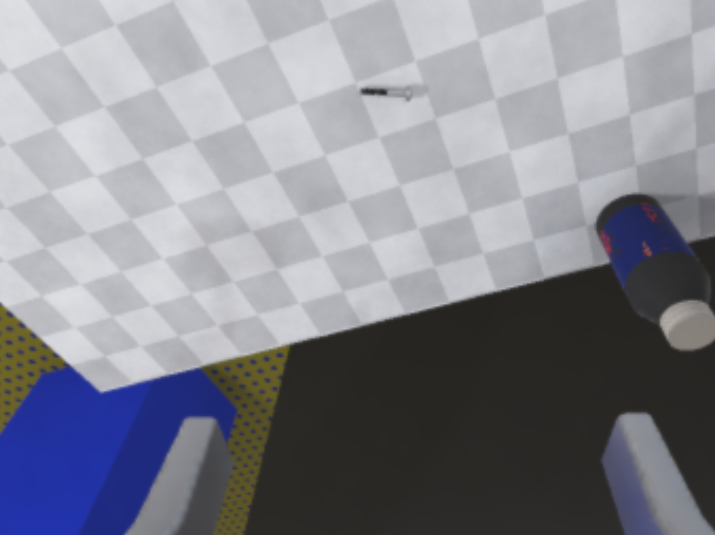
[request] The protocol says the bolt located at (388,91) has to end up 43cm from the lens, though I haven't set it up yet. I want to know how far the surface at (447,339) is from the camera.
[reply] ~85.3cm.
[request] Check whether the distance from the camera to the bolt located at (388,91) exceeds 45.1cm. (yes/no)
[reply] No.
